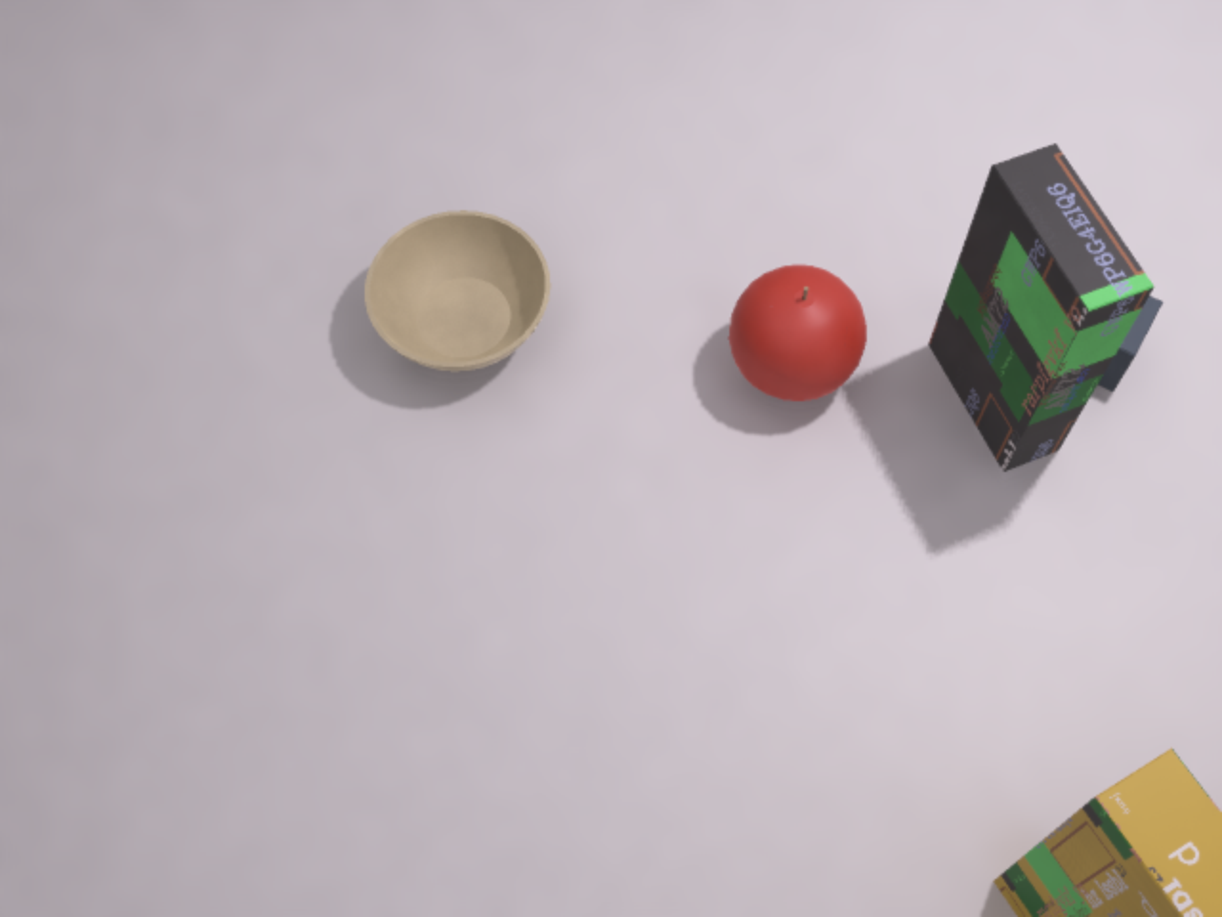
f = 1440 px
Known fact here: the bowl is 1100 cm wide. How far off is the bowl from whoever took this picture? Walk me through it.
1100 cm can't be right, so I'll go by the picture.
Actual size ≈ 10.9 cm
Endpoints: (365, 290), (548, 290)
Size in the image = 548 − 365 = 183 px
Distance = focal length × actual size / size in the image = 1440 × 10.9 / 183 = 85.8 cm
